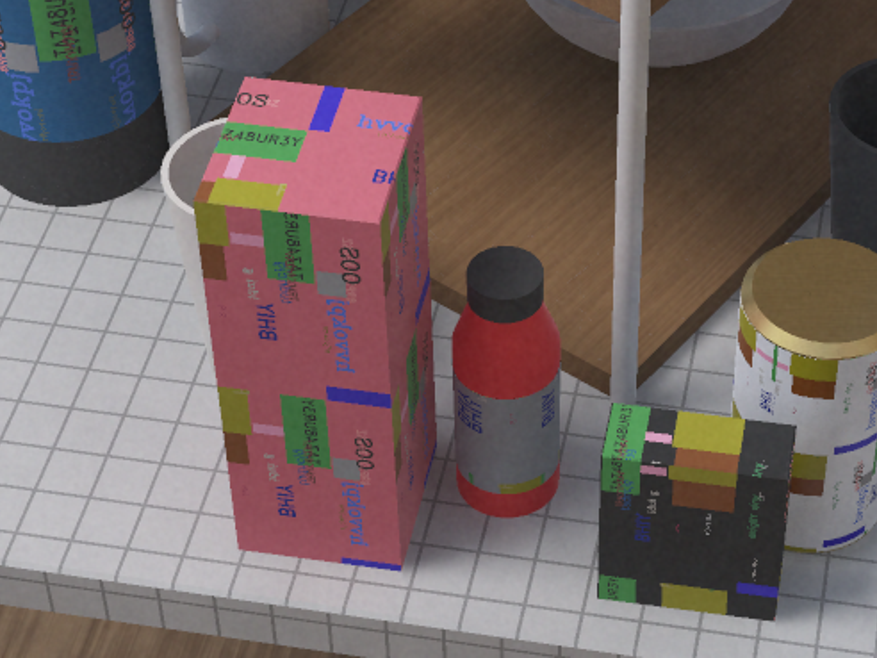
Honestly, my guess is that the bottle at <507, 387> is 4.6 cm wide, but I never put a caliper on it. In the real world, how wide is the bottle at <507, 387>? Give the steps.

Distance from the camera ≈ 97.9 cm
Endpoints: (453, 382), (558, 382)
Apparent span = 558 - 453 = 105 px
Focal length ≈ 2470 px
Actual span = distance from the camera * apparent span / focal length = 97.9 * 105 / 2470 = 4.2 cm
